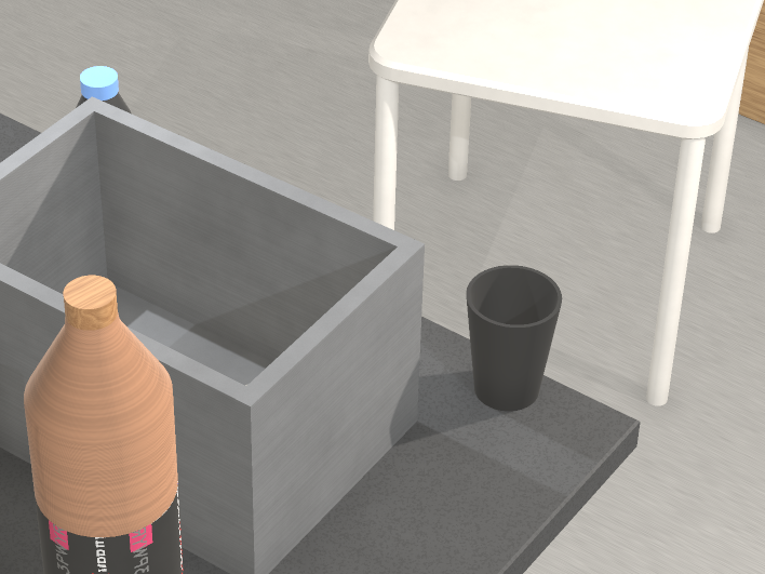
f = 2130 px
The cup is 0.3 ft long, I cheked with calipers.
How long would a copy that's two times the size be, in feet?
0.6
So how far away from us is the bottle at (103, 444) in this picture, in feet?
3.4
